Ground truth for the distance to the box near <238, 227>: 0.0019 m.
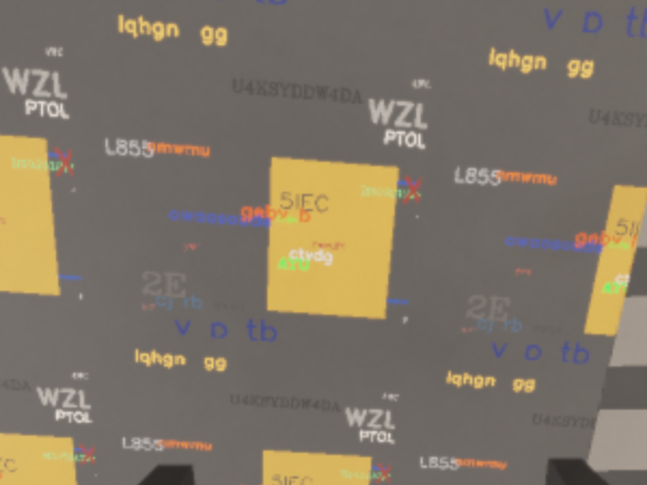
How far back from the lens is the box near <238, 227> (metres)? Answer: That 0.0019 m doesn't fit this picture. I'd estimate 0.135 m.
